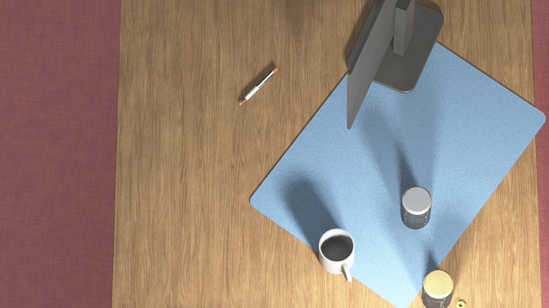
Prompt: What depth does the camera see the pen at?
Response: 5.34 m

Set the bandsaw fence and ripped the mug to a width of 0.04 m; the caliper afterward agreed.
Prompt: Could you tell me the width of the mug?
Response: 0.04 m

